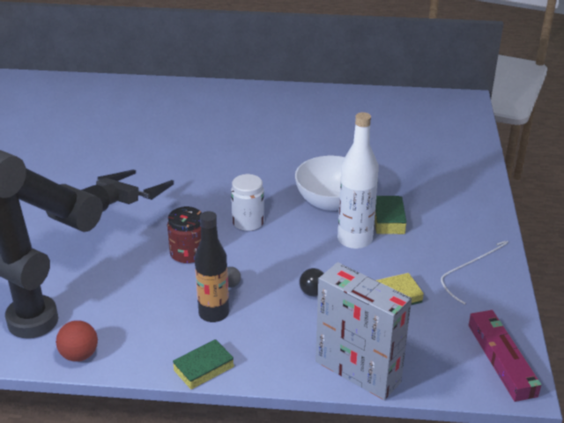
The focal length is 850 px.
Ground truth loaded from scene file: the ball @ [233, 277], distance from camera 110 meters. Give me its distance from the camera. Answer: Roughly 1.69 meters. The 110 meters figure must have the wrong number or unit.
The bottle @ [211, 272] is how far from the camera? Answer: 1.57 meters
